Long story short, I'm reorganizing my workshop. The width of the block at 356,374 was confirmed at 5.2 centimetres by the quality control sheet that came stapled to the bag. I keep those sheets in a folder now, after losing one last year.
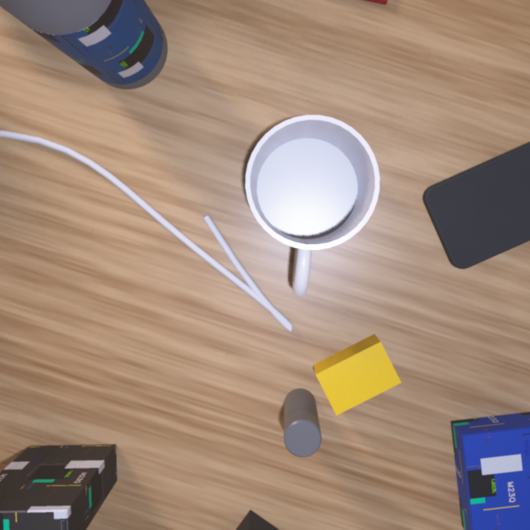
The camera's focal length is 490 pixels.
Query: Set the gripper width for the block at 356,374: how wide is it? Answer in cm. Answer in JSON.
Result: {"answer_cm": 5.2}
